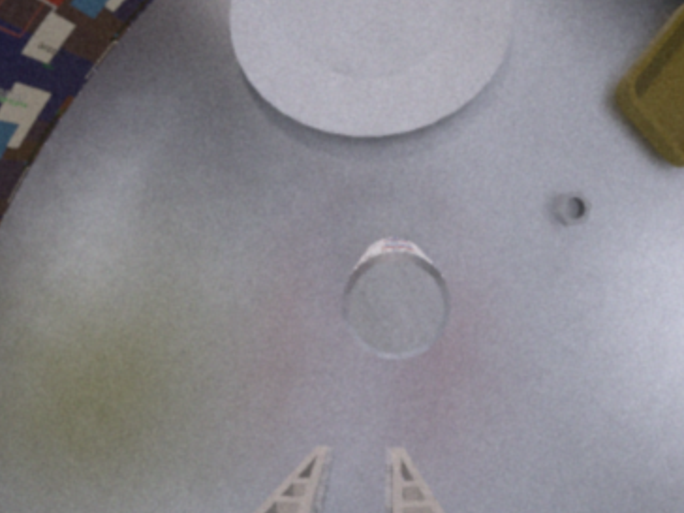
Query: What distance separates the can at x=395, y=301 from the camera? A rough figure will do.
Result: Around 21 cm.
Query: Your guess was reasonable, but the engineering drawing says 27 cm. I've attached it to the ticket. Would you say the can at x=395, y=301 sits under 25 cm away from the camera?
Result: No.
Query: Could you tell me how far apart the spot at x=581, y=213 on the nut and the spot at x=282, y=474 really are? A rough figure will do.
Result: Around 43 cm.
